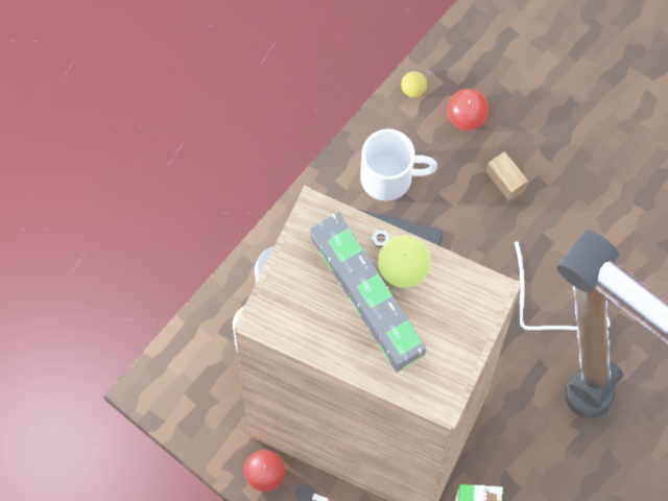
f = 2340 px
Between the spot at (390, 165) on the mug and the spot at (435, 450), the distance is 0.72 m.
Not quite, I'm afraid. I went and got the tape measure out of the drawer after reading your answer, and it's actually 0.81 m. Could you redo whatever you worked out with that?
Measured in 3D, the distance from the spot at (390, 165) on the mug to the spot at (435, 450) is 0.81 m.
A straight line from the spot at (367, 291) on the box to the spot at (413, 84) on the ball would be 0.91 m long.
